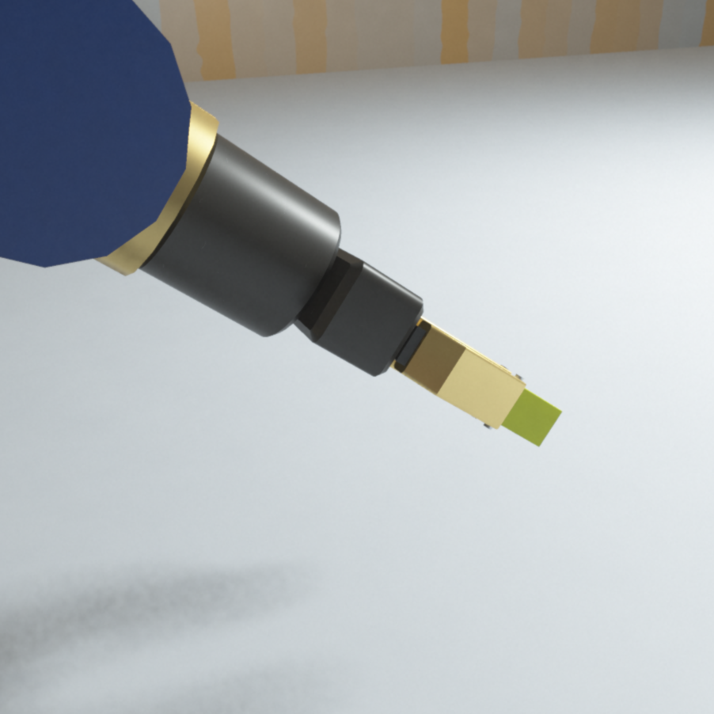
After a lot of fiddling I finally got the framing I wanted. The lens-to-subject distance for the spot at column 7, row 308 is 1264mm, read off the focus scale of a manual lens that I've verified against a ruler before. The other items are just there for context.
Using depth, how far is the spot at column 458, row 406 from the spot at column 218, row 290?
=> roughly 166mm
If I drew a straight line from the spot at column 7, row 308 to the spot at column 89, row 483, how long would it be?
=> roughly 576mm
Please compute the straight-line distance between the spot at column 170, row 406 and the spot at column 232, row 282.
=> roughly 505mm
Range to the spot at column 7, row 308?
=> 1264mm
